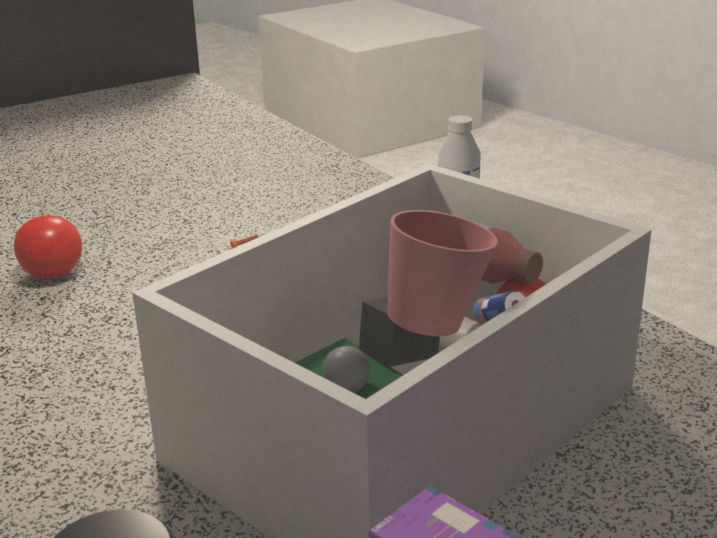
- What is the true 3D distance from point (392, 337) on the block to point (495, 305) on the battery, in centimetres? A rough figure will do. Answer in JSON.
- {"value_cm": 10}
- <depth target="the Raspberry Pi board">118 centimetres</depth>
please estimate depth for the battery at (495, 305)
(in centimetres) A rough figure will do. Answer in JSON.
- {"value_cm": 88}
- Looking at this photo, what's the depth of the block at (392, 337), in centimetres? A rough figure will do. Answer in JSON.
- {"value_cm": 85}
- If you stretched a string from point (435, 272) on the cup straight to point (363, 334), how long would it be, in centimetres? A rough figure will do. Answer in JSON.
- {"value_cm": 13}
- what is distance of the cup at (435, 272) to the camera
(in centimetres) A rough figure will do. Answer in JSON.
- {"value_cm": 79}
